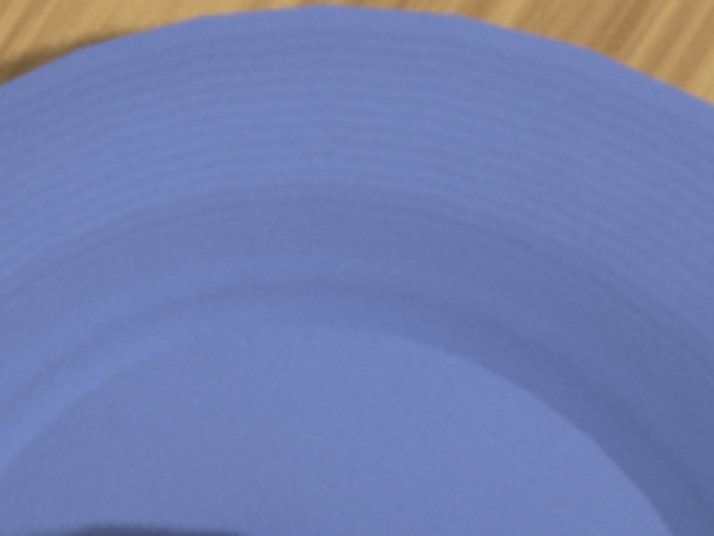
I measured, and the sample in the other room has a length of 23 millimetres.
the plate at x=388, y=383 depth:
136 millimetres
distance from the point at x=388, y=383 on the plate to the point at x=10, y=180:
63 millimetres
